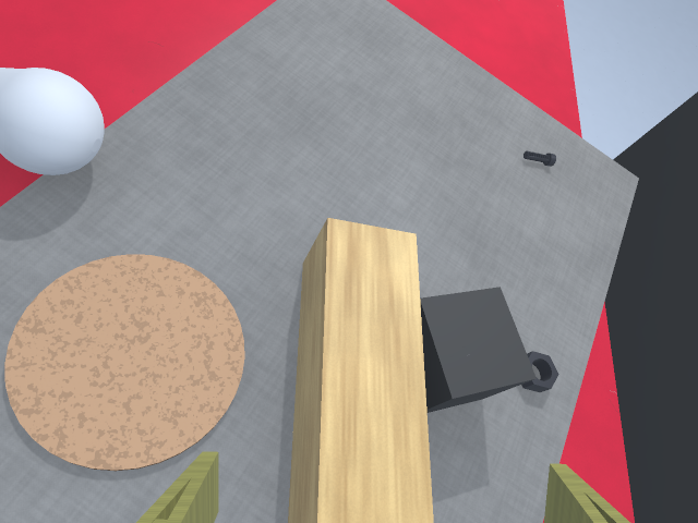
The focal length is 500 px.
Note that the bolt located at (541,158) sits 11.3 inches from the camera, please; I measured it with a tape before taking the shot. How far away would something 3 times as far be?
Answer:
33.9 inches.
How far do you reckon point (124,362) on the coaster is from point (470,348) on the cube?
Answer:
About 4.7 inches.
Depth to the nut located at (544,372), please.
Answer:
About 8.8 inches.
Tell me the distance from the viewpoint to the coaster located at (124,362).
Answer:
About 6.8 inches.
